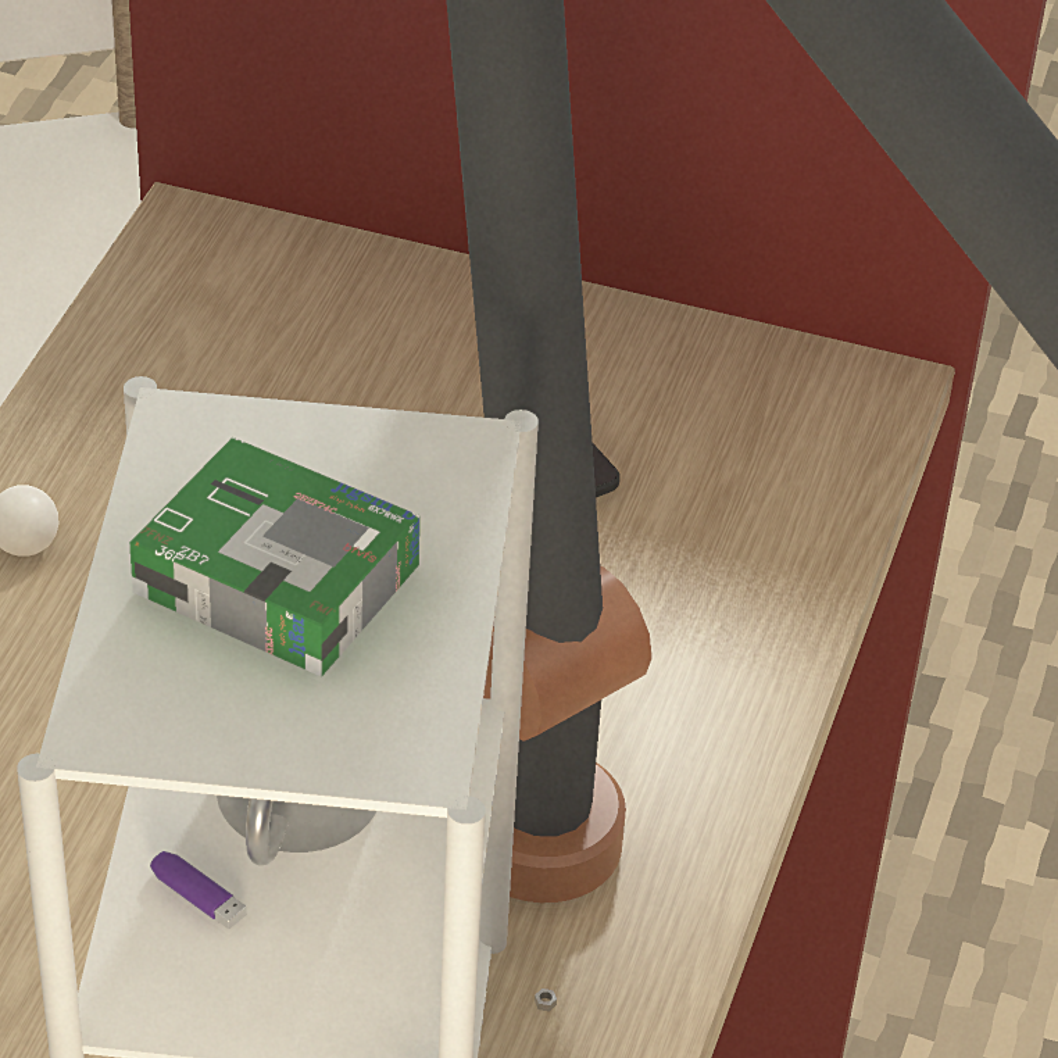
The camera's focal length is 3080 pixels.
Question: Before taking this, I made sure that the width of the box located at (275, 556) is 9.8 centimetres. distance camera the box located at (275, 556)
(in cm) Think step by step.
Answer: Real size = 9.8 cm (as stated)
Opposite edges: (167, 505), (385, 602)
Size in the image = √((385 - 167)² + (602 - 505)²) = 239 px
Distance = focal length × real size / size in the image = 3080 × 9.8 / 239 = 126.3 cm
